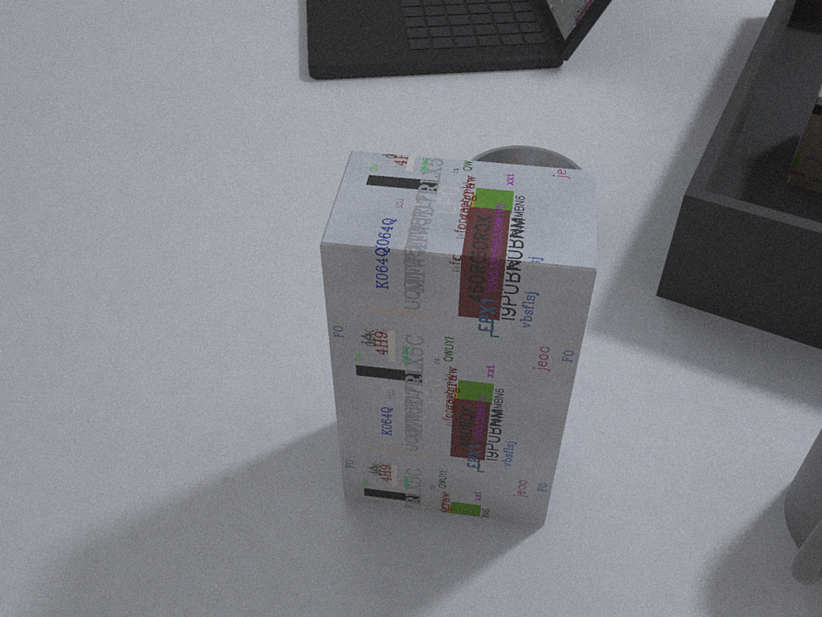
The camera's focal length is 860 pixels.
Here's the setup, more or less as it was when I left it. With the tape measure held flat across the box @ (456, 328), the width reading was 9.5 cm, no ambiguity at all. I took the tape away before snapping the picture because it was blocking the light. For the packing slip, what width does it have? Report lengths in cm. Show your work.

Physical size: about 9.5 cm, as given
No estimate is needed, so the answer is 9.5 cm.
